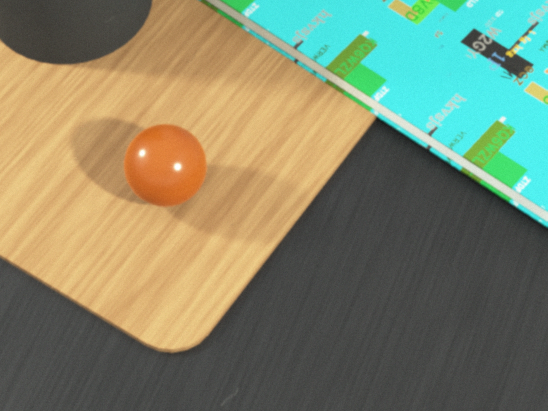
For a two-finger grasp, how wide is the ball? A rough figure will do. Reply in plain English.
The width of the ball is 3 cm.
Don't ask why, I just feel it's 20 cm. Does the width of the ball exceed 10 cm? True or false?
false
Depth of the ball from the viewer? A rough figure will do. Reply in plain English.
The range from the camera to the ball is 59 cm.
